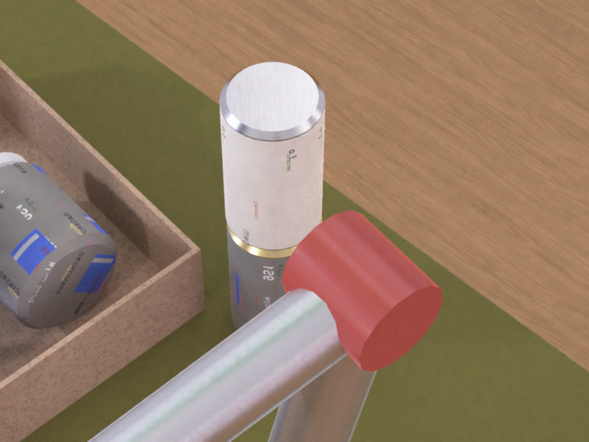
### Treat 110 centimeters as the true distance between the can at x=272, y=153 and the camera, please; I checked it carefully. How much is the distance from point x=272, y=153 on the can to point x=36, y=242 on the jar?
I get 25.8 centimeters.

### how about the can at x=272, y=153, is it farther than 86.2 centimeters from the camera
yes

